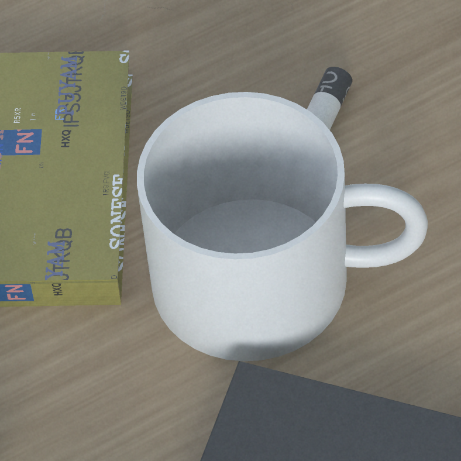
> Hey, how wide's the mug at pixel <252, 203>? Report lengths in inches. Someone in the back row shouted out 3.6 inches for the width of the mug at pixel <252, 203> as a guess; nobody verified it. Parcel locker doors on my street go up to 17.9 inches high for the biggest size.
Roughly 4.5 inches.
